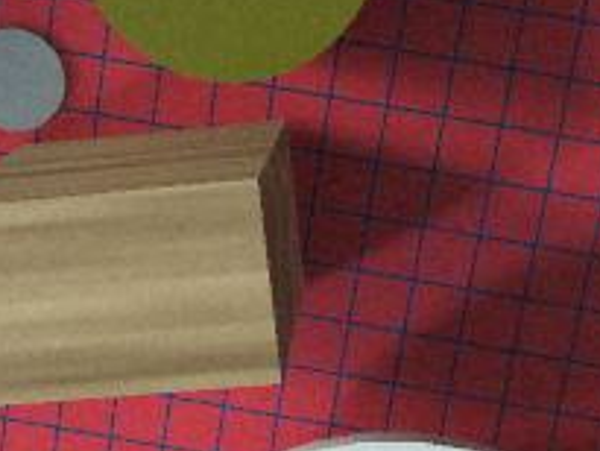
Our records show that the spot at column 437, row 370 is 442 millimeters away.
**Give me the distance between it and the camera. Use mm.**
The camera is 442 millimeters from the spot at column 437, row 370.

